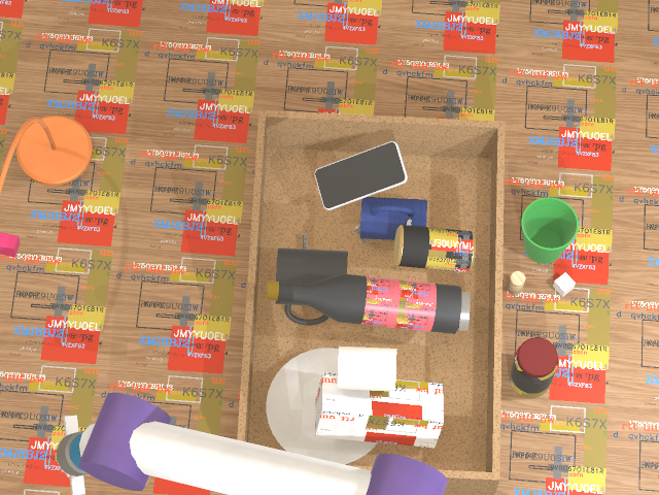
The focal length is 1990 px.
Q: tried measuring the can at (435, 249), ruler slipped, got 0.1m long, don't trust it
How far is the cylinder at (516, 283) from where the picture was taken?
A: 3.2m
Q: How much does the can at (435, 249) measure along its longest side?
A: 0.13m
